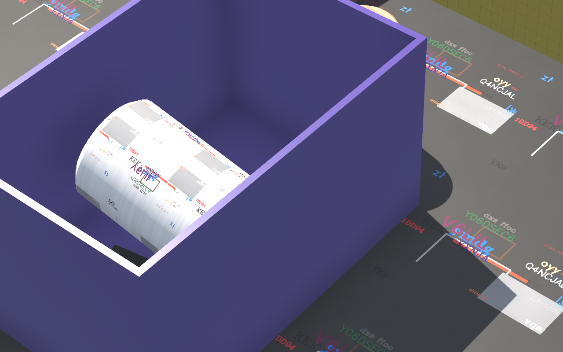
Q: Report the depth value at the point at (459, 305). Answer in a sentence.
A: It's about 1162 mm away.
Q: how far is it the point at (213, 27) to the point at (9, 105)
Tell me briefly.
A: 219 mm or so.
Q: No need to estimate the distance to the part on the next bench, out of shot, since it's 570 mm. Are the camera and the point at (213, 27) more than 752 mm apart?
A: yes
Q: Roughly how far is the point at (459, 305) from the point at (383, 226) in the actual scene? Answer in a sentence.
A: It comes to 90 mm.
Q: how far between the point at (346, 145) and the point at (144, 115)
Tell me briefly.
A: approx 149 mm
